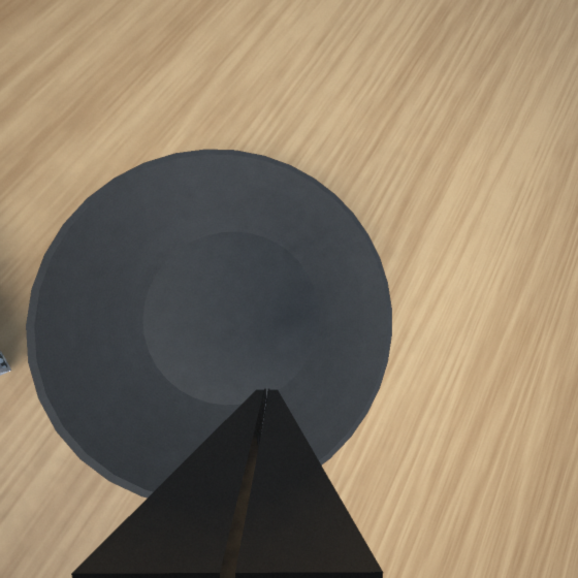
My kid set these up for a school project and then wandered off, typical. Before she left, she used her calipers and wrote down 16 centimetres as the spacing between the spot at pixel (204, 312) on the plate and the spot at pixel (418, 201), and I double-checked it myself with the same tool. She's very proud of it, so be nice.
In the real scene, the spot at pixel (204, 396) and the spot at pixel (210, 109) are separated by 16 centimetres, point to point.
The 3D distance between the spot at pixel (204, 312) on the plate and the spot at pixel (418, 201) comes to 16 centimetres.
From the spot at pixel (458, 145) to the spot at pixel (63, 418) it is 28.5 centimetres.
